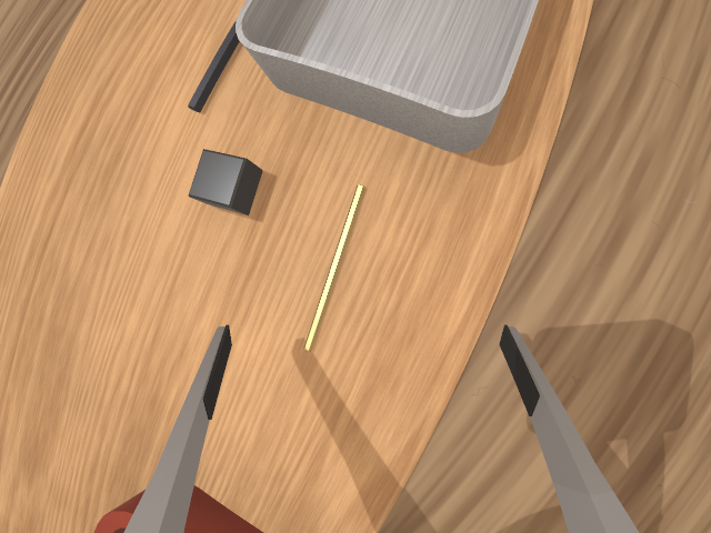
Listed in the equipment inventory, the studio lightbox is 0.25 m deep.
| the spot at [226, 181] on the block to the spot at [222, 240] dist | 0.03 m |
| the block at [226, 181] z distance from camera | 0.15 m |
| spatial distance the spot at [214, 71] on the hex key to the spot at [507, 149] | 0.12 m |
